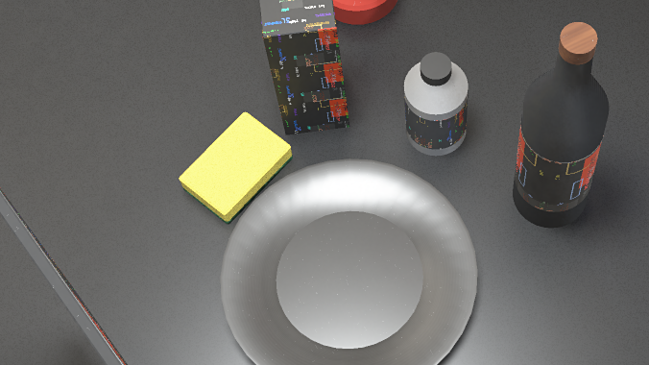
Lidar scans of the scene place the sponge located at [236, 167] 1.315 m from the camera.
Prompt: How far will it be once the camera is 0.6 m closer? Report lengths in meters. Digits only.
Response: 0.715

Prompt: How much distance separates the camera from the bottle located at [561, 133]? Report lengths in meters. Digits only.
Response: 1.114

